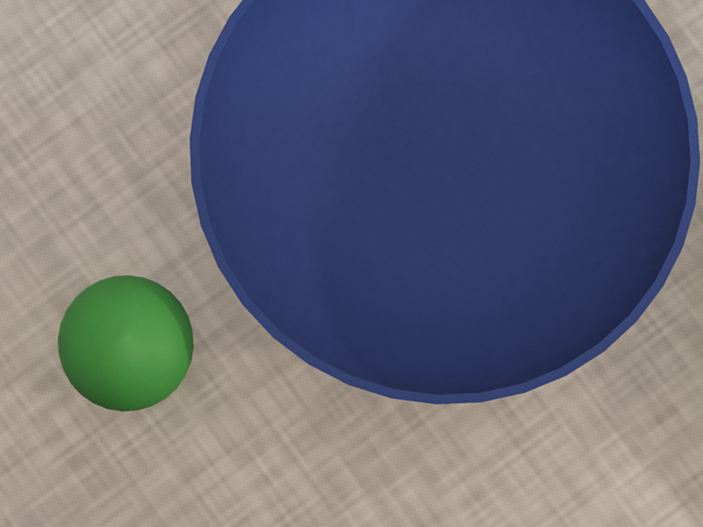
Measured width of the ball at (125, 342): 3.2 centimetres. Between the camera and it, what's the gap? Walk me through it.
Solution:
Real size = 3.2 cm (given)
Edges: (58, 343), (192, 343)
Size in pixels = 192 - 58 = 134 px
Focal length ≈ 3400 px
Distance = focal length * real size / size in pixels = 3400 * 3.2 / 134 = 81.2 cm
